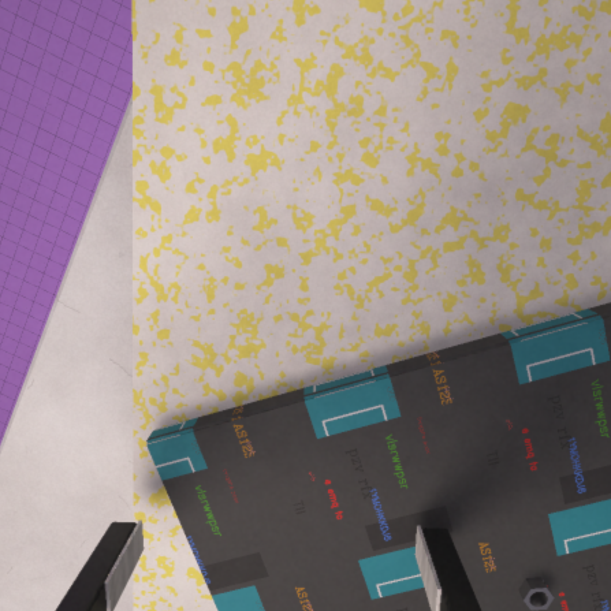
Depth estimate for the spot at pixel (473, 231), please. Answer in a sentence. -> The spot at pixel (473, 231) has a depth from the camera of 6.2 inches.
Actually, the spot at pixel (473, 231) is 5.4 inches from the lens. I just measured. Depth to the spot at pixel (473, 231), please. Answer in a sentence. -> The spot at pixel (473, 231) sits 5.4 inches from the camera.
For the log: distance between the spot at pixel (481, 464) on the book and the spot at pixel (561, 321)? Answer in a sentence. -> The Euclidean distance from the spot at pixel (481, 464) on the book to the spot at pixel (561, 321) measures 1.9 inches.
